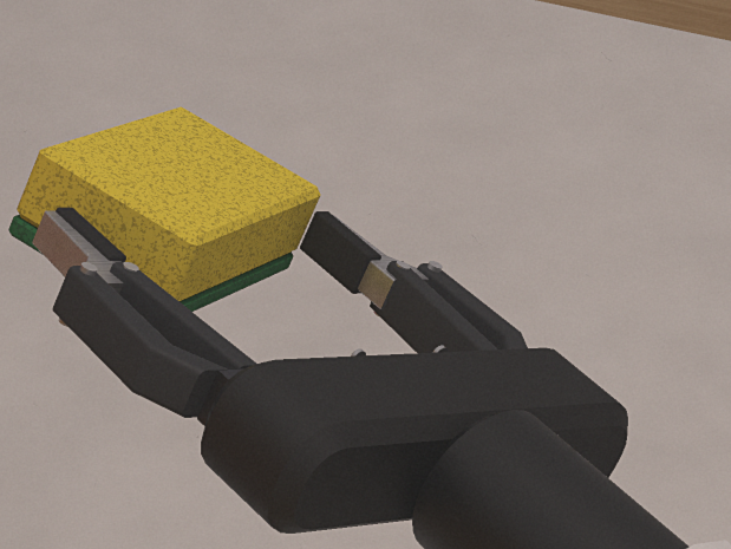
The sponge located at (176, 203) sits 764mm from the camera.
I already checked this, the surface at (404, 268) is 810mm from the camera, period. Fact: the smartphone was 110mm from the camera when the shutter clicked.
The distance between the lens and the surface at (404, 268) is 810mm.
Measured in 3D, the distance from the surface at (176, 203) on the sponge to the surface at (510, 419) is 125mm.
